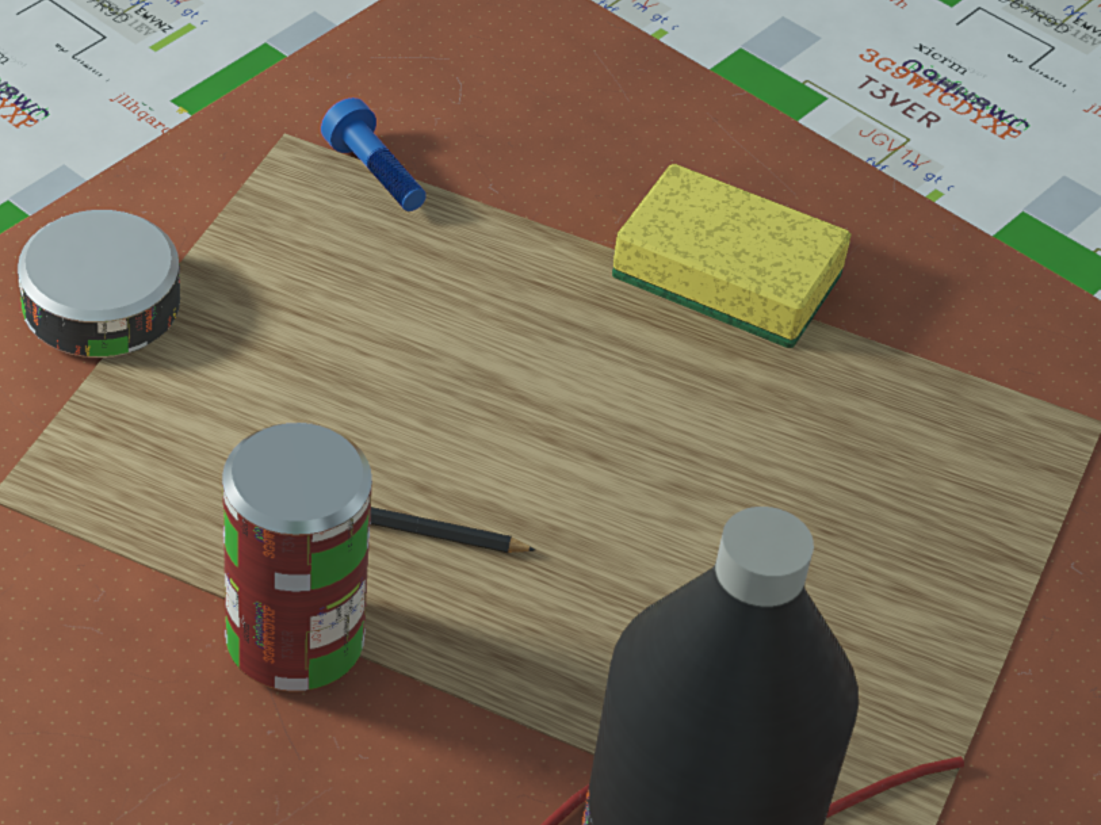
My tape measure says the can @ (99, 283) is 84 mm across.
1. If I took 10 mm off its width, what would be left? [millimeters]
That comes to 74 mm.
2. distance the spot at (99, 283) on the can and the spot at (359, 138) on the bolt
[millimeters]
193 mm
